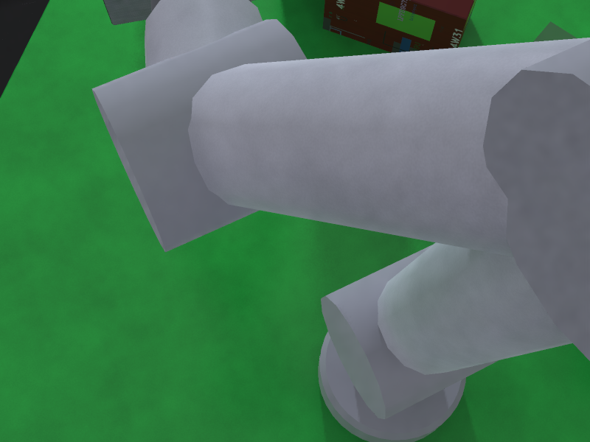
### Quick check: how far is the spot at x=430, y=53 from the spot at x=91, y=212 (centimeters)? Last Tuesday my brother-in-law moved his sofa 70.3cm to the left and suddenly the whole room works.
Roughly 46.6cm

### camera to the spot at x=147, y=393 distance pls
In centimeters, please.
Roughly 61.5cm

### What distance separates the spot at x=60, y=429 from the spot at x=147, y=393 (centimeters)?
Roughly 6.8cm

